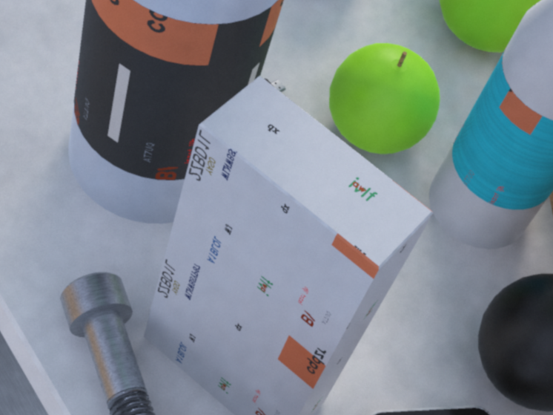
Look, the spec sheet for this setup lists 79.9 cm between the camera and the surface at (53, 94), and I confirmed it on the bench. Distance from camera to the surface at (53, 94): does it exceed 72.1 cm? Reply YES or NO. YES
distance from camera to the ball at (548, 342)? 68.1 cm
